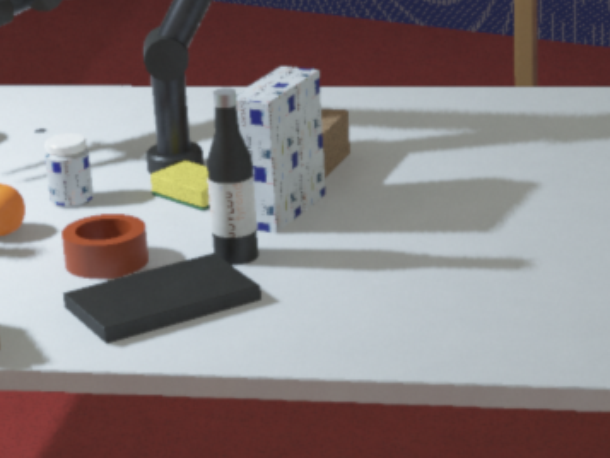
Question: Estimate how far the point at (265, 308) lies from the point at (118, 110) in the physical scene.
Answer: Approximately 0.86 m

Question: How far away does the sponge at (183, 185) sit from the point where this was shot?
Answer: Approximately 2.55 m

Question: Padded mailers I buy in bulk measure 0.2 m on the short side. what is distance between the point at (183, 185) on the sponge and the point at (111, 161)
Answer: Approximately 0.24 m

